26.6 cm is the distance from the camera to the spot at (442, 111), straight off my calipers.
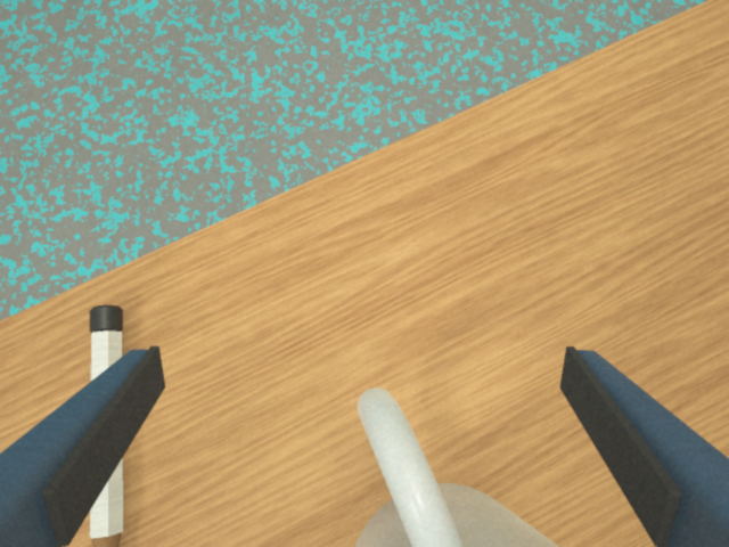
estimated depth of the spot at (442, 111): 26.6 cm
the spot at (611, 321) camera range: 24.3 cm
